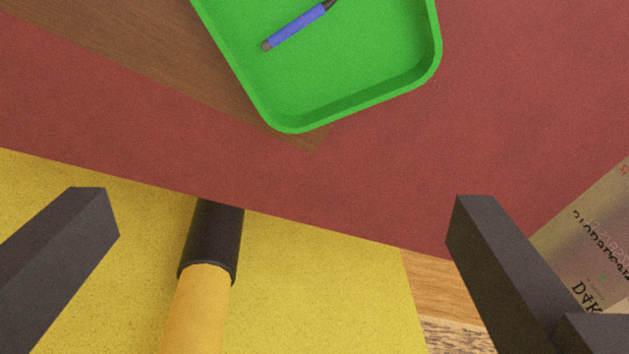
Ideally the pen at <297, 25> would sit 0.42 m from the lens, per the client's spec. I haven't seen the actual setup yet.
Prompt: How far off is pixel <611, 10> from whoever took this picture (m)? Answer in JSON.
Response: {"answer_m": 0.344}

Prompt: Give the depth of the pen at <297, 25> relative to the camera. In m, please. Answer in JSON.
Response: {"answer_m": 0.324}

